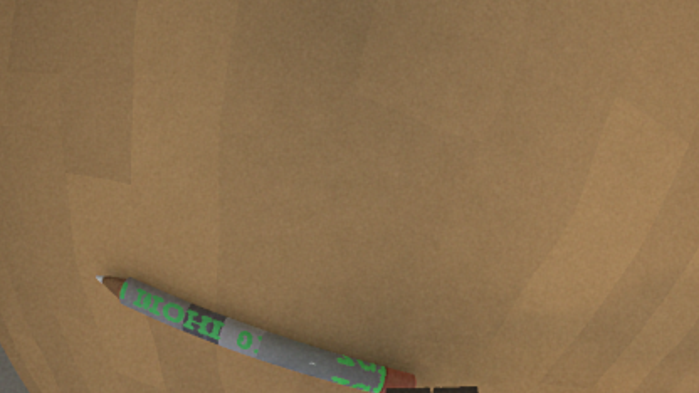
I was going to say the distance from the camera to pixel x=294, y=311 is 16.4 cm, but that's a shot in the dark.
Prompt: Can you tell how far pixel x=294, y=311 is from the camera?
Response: 13.2 cm

